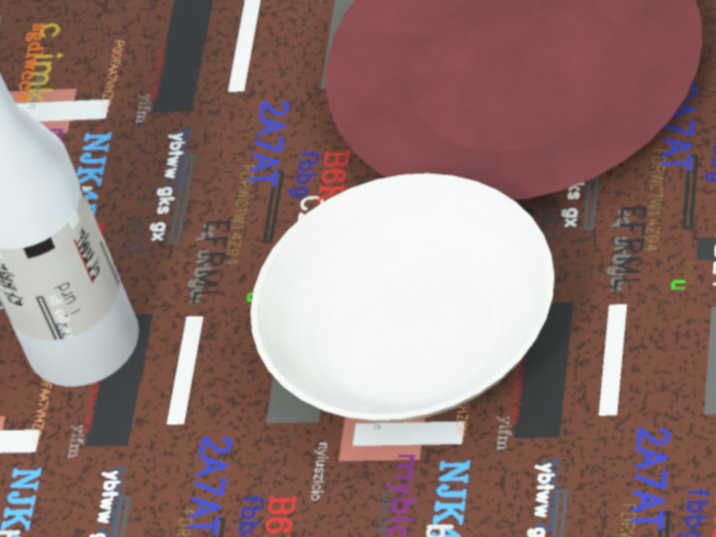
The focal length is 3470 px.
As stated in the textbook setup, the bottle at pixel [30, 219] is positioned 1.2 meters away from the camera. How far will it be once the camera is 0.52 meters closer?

That would be 0.68 meters.

